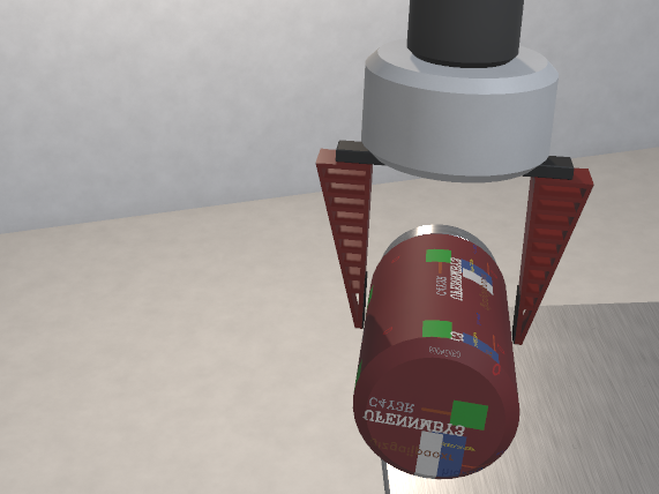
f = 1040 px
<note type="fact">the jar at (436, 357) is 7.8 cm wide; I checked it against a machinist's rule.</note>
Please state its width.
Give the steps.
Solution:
True span ≈ 7.8 cm (from the question)
Answer: 7.8 cm
